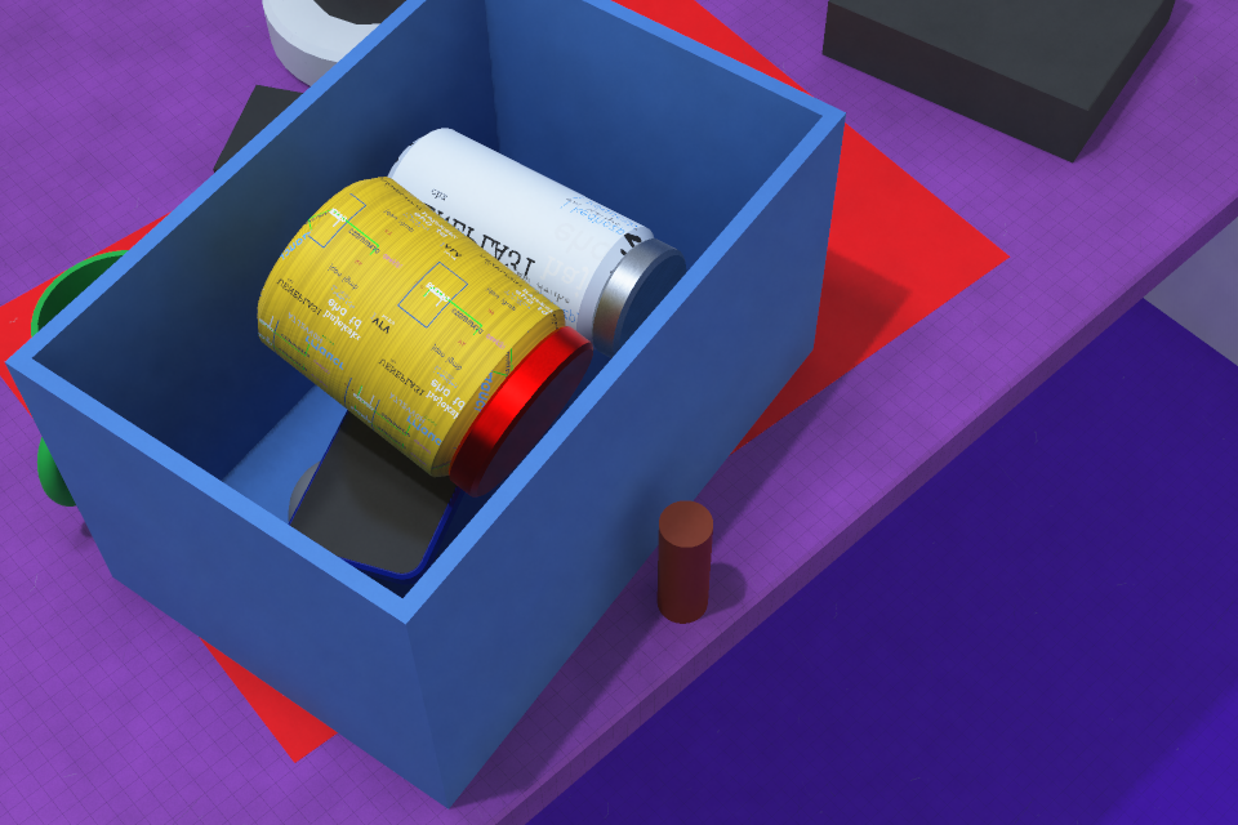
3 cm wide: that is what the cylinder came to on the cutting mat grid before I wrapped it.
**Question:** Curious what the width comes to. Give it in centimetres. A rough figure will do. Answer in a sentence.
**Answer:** That's given as 3 cm.

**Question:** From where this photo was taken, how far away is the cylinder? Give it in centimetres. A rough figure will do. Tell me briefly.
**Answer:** 101 cm from the camera.

